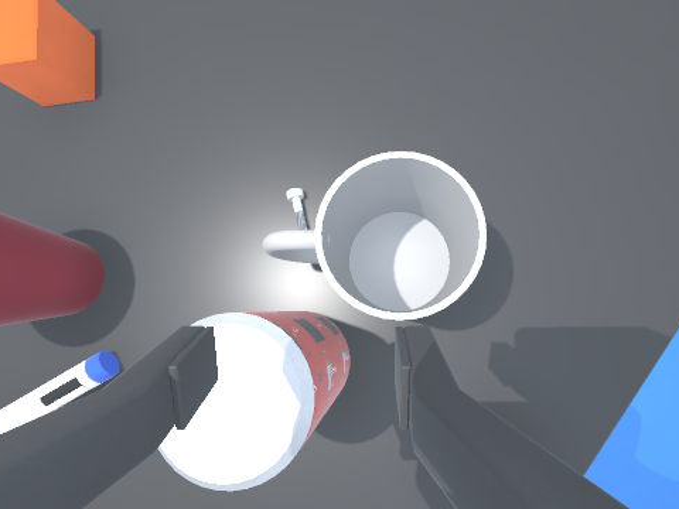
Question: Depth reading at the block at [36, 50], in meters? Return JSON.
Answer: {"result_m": 0.274}

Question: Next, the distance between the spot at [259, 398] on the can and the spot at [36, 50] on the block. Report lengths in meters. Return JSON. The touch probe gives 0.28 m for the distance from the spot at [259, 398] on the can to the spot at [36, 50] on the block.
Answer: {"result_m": 0.28}

